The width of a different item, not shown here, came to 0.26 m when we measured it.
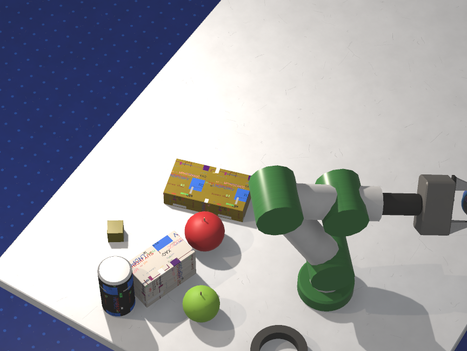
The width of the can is 0.06 m.
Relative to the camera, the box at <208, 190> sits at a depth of 2.87 m.
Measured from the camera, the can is 2.65 m away.
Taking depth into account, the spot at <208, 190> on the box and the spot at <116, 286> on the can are 0.33 m apart.
